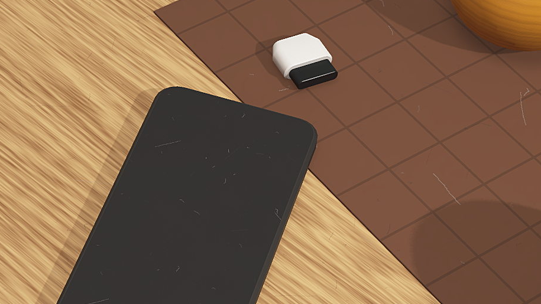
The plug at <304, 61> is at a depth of 89 cm.
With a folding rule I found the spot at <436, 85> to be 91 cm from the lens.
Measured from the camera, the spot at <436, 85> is 91 cm away.
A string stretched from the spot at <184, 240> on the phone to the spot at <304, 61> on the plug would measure 13 cm.
